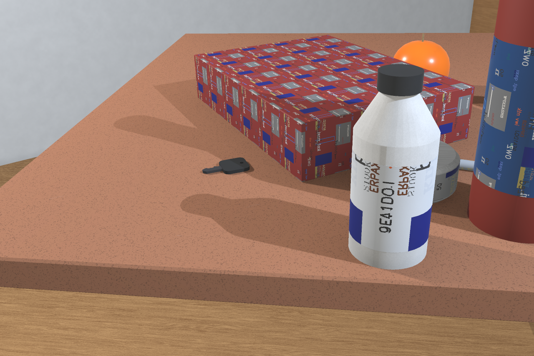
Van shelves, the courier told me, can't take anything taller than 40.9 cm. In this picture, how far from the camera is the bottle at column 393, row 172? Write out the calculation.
True size ≈ 14.6 cm
Endpoints: (390, 269), (399, 64)
Size in pixels = √((399 − 390)² + (269 − 64)²) = 205 px
Focal length ≈ 550 px
Distance from the camera = focal length × true size ÷ size in pixels = 550 × 14.6 ÷ 205 = 39.2 cm
